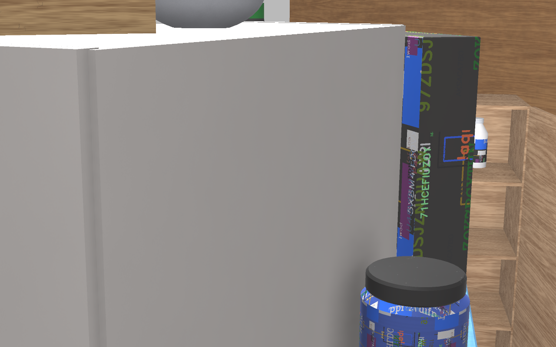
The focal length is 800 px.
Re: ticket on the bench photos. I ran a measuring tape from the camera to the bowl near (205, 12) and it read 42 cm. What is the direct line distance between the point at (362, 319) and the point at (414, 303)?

4 cm

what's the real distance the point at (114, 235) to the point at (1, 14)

12.6 cm

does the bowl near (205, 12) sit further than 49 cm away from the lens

Nope

